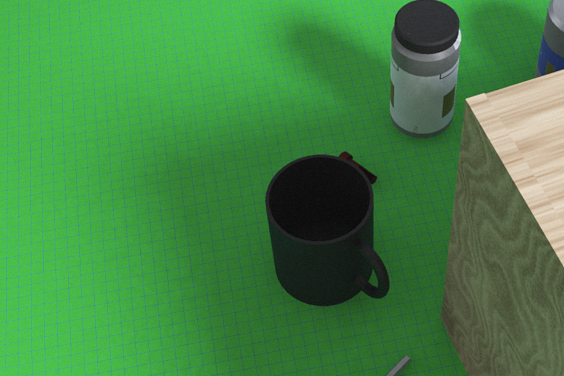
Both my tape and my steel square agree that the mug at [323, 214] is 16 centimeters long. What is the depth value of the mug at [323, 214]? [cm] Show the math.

Real size ≈ 16.0 cm (as stated)
Opposite edges: (313, 155), (336, 304)
Size in the image = √((336 − 313)² + (304 − 155)²) = 151 px
Focal length ≈ 1010 px
Depth = focal length × real size / size in the image = 1010 × 16.0 / 151 = 107.0 cm
